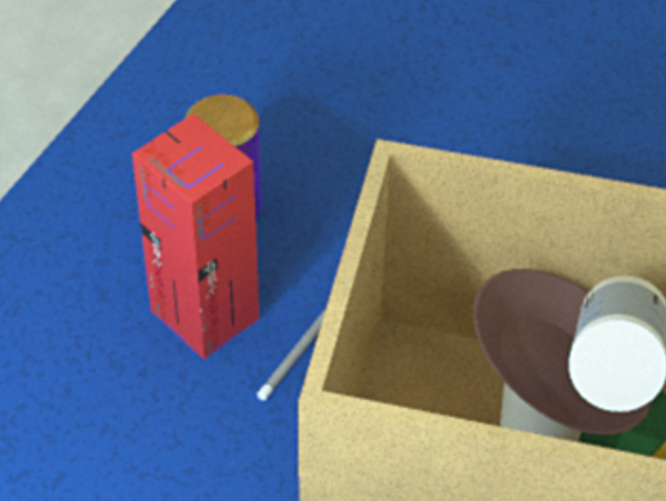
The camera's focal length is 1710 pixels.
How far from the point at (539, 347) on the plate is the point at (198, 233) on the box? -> 0.9 ft
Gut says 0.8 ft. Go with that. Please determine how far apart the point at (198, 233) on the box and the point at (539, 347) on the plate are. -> 0.9 ft
